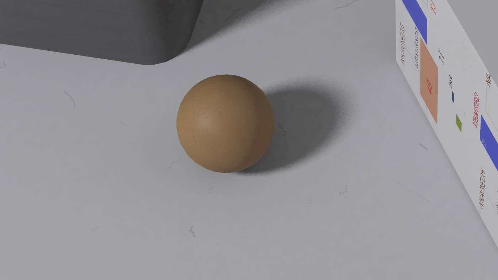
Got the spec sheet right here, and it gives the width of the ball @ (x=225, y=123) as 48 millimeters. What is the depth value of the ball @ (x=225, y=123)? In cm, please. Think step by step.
True span = 4.8 cm, as given
Edge pixels: (190, 88), (260, 158)
Apparent span = √((260 - 190)² + (158 - 88)²) = 99 px
Focal length ≈ 1720 px
Distance from the camera = focal length · true span / apparent span = 1720 · 4.8 / 99 = 83.4 cm
